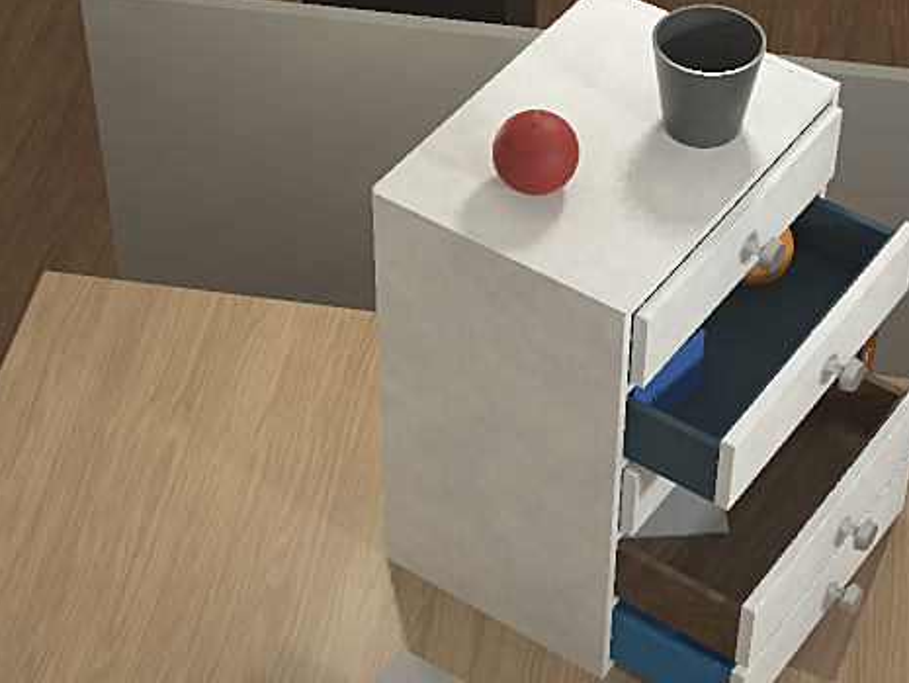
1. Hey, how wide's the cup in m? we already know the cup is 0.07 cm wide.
Roughly 0.07m. The 0.07 cm figure must have the wrong number or unit.
